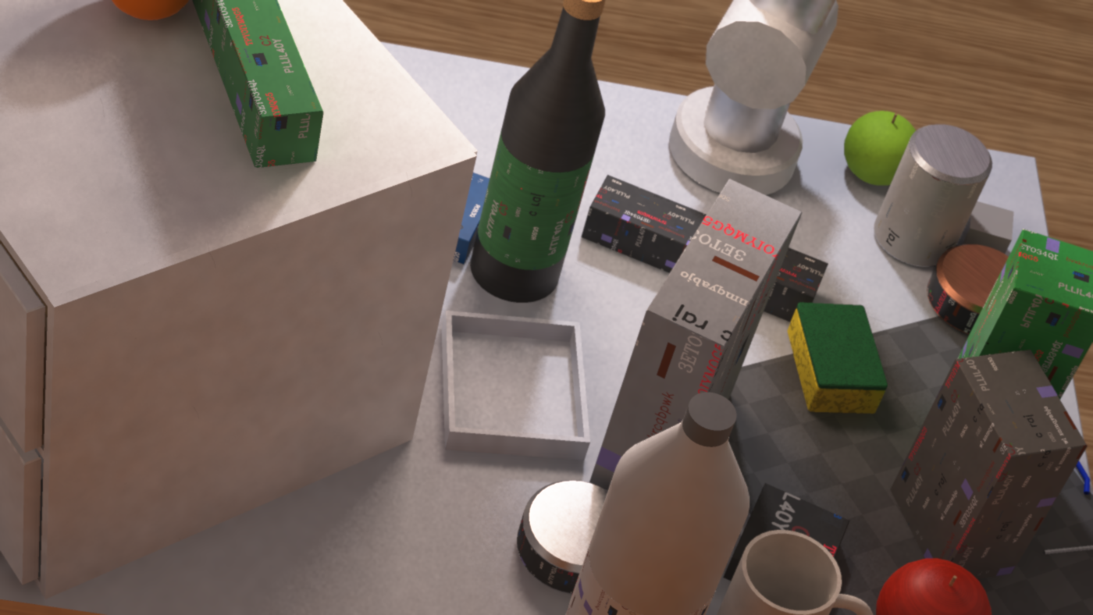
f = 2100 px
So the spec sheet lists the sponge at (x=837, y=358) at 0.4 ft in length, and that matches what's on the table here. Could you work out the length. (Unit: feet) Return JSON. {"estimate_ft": 0.4}
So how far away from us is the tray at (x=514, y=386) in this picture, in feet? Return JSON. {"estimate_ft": 6.9}
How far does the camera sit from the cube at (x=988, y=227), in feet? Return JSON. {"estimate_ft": 7.7}
